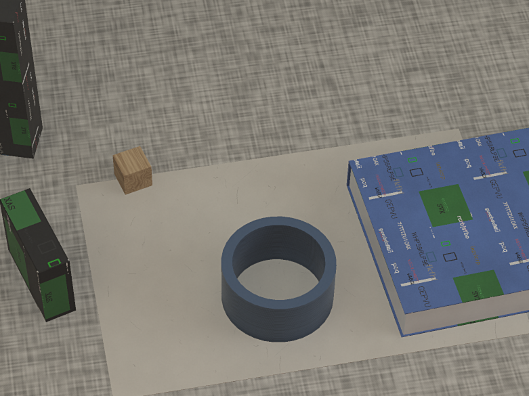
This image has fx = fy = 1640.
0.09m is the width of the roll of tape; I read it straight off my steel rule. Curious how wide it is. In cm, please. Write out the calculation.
True size: about 9.0 cm (your figure)
No estimate is needed, so the answer is 9.0 cm.
